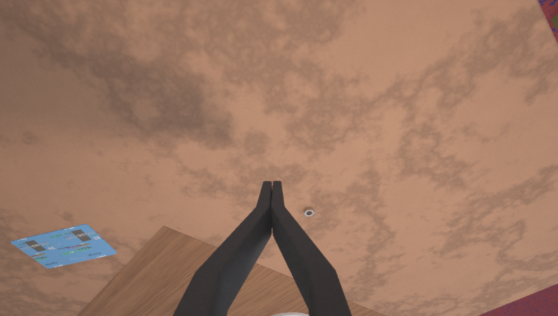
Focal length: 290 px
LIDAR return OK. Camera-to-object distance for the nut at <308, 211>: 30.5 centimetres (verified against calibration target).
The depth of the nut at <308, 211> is 30.5 centimetres.
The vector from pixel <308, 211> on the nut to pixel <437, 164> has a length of 13.2 centimetres.
